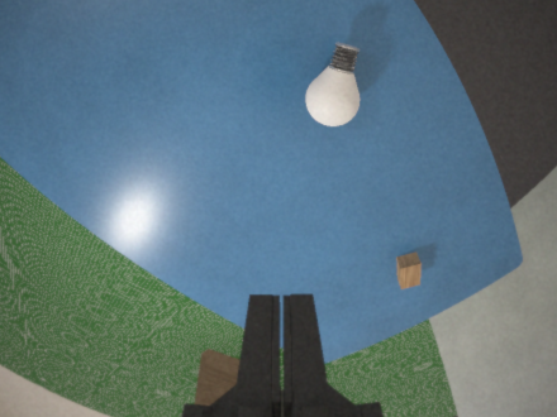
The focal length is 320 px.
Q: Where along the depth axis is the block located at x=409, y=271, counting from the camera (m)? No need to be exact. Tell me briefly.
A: Relative to the camera, the block located at x=409, y=271 sits at a depth of 0.26 metres.
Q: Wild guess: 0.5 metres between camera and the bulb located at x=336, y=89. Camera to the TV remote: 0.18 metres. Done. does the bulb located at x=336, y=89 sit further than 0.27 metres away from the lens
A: no
